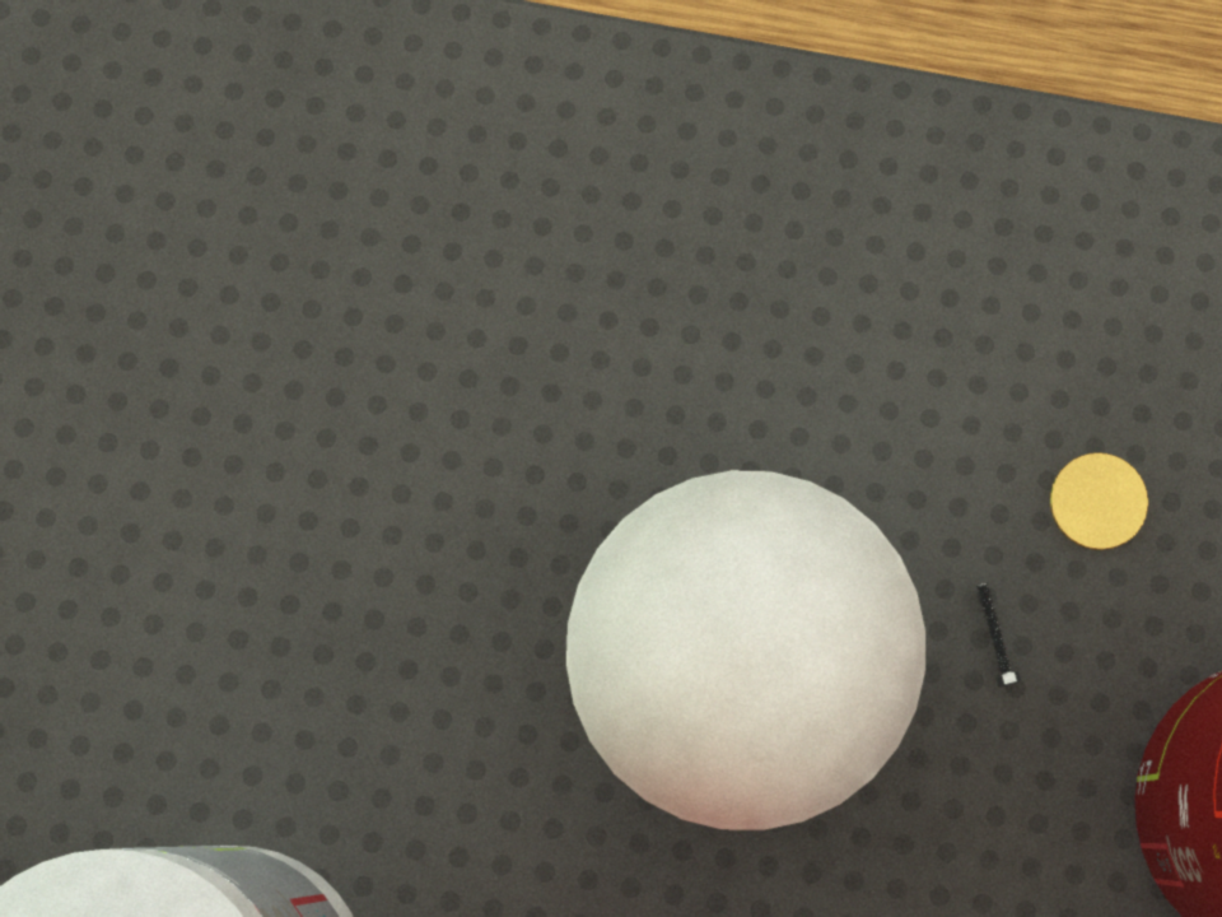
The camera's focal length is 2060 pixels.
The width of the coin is 2.2 cm.
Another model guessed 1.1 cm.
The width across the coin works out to 2.2 cm.
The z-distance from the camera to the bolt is 46.4 cm.
